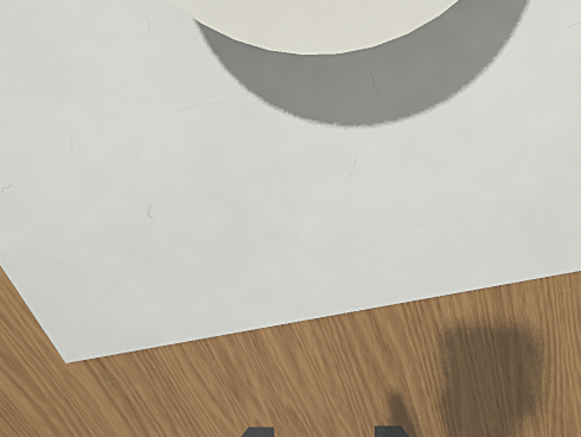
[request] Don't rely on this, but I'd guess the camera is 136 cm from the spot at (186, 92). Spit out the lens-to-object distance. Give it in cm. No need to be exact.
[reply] roughly 25 cm
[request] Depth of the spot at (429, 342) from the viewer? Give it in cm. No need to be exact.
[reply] roughly 32 cm
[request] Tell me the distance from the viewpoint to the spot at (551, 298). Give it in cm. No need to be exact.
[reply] roughly 30 cm
